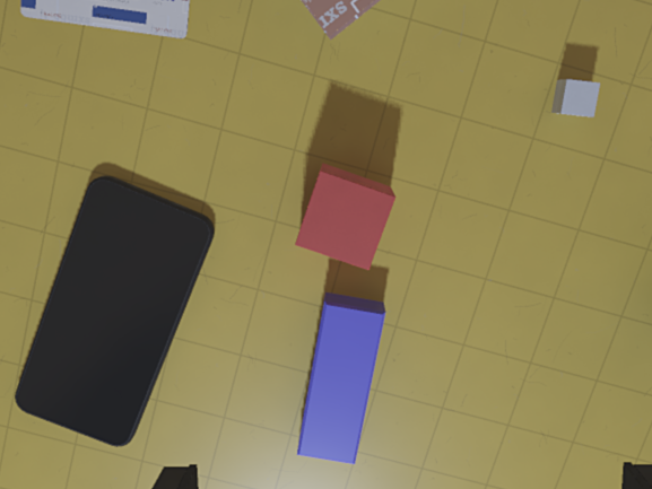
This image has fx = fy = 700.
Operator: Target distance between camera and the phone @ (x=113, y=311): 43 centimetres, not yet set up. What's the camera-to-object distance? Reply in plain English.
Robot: The phone @ (x=113, y=311) sits about 39.1 centimetres away.
